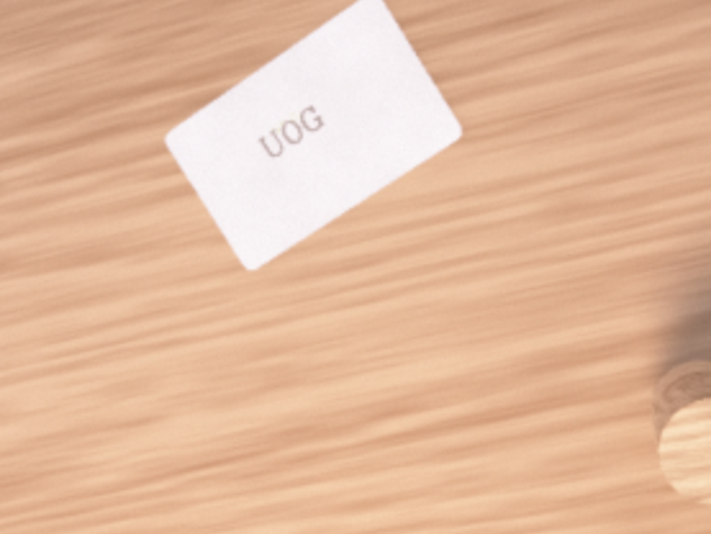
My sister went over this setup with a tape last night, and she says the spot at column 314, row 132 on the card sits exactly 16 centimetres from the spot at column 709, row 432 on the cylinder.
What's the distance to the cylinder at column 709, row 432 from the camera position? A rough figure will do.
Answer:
It's 37 centimetres away.
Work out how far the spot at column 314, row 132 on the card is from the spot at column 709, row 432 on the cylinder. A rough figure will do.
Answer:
The answer is 16 centimetres.
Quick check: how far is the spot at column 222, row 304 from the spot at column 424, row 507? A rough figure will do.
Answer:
Straight line: 10 centimetres.
